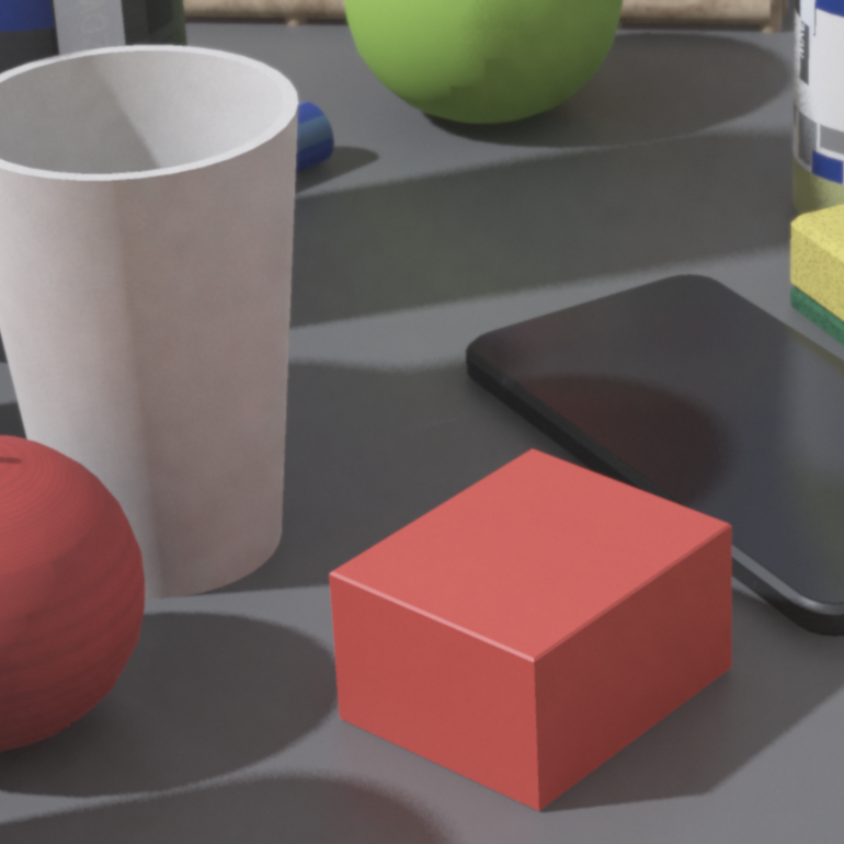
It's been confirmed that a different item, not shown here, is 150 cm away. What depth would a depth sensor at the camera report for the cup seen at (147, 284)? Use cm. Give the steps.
Actual size: about 6.2 cm
Endpoints: (7, 354), (291, 283)
Size in pixels = sqrt((291 - 7)^2 + (354 - 283)^2) = 293 px
Focal length: about 3000 px
Depth = focal length * actual size / size in pixels = 3000 * 6.2 / 293 = 63.5 cm
